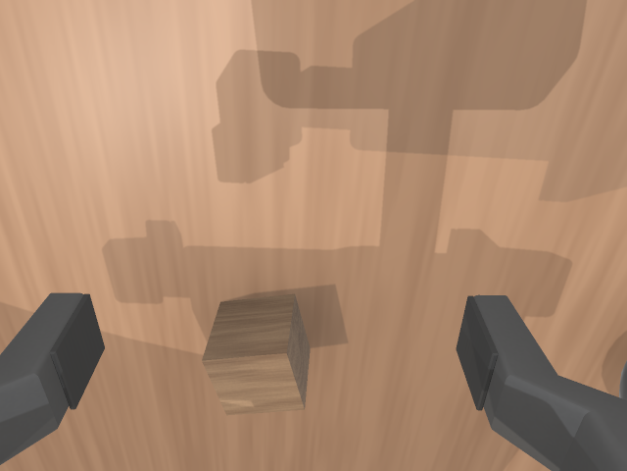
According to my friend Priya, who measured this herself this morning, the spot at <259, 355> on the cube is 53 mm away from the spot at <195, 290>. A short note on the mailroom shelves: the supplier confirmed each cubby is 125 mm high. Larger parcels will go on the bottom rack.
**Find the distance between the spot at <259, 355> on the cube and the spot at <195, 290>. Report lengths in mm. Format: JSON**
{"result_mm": 53}

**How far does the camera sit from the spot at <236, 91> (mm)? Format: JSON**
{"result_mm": 188}

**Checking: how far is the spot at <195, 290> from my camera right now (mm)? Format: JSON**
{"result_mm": 245}

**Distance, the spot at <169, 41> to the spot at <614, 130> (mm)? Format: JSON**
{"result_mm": 167}

